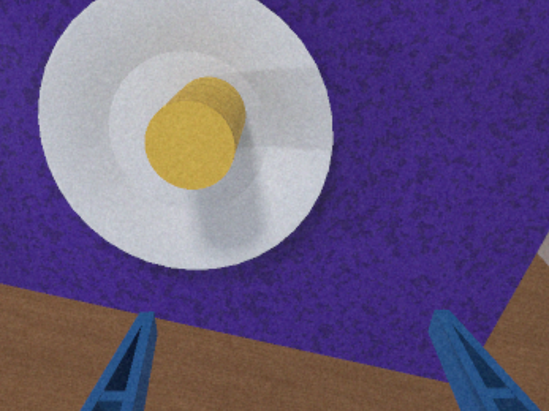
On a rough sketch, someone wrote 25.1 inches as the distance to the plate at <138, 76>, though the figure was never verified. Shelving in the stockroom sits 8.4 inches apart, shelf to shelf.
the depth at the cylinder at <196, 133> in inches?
10

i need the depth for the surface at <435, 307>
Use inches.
15.3

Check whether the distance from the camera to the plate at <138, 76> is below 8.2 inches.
no

